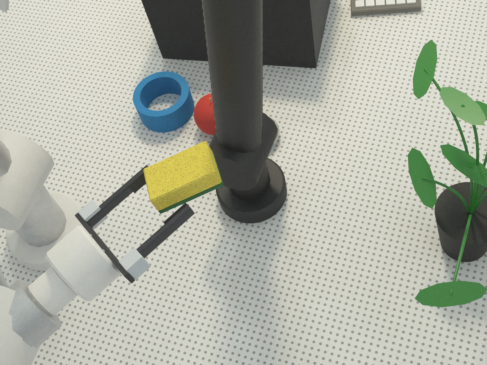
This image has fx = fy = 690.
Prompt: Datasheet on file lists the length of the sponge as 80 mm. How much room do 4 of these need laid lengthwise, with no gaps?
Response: That comes to 320 mm.

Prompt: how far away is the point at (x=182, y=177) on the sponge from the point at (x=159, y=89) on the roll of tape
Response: 402 mm

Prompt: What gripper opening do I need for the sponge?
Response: 54 mm

